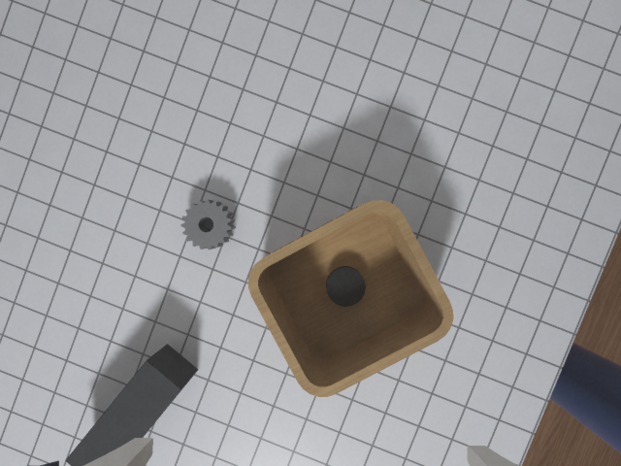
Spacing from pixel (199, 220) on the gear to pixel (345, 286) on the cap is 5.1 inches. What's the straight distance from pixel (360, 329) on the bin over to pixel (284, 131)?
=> 7 inches
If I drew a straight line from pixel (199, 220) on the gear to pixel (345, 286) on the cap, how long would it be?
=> 5.1 inches
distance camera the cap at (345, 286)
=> 13.8 inches
